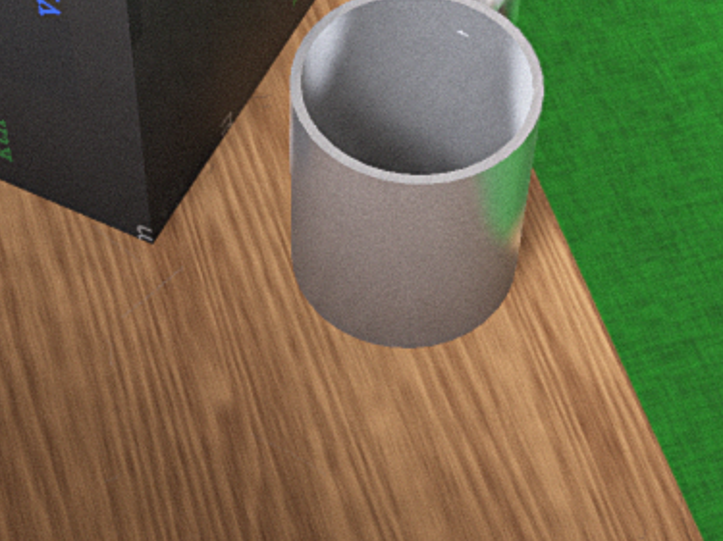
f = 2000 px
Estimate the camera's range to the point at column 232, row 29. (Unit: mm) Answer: 622mm.
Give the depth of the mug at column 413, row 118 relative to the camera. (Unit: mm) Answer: 628mm.
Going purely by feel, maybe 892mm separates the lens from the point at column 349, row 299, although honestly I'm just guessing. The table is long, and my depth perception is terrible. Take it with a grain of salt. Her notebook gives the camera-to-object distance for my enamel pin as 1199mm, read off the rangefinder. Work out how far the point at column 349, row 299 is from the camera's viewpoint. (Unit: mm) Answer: 598mm.
